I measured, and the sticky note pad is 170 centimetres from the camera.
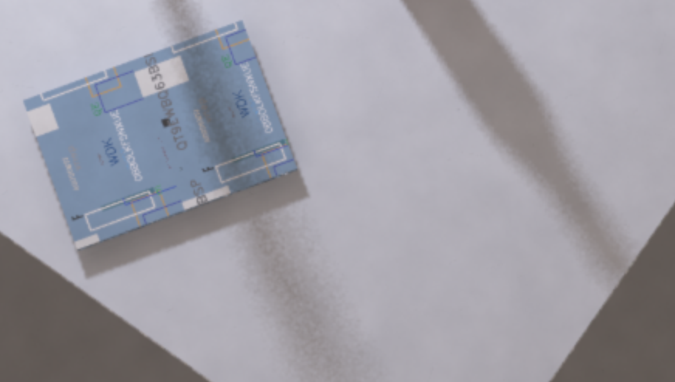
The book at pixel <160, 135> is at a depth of 235 centimetres.
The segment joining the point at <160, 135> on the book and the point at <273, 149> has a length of 12 centimetres.
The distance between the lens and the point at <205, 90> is 235 centimetres.
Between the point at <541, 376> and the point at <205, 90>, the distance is 47 centimetres.
